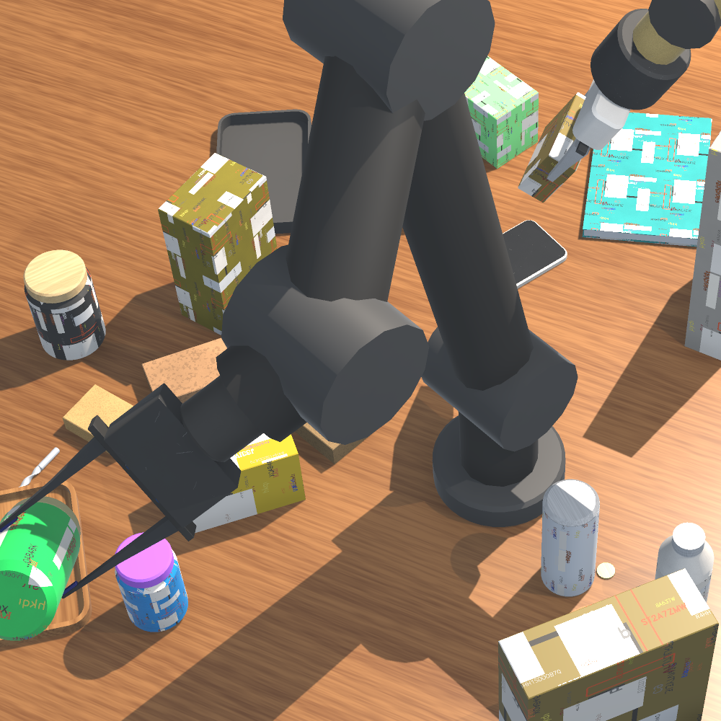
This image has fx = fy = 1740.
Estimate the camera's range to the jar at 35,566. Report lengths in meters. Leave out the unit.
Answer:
1.27
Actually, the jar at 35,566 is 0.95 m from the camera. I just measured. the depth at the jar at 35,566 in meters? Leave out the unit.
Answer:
0.95
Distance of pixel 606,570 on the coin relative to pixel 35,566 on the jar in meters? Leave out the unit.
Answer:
0.5
